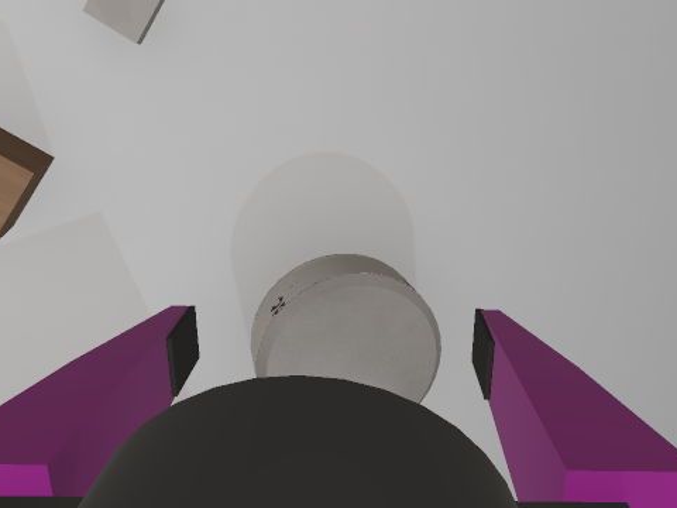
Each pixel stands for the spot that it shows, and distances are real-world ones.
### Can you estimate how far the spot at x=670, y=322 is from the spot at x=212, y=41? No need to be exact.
Measured point to point, the spot at x=212, y=41 and the spot at x=670, y=322 are 30 centimetres apart.

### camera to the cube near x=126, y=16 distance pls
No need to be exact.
The depth of the cube near x=126, y=16 is 21 centimetres.

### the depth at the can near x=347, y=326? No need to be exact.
The camera sees the can near x=347, y=326 at a depth of 25 centimetres.

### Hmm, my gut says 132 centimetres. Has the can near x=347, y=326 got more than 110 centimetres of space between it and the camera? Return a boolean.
false

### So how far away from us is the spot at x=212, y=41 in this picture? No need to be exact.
The range from the camera to the spot at x=212, y=41 is 24 centimetres.

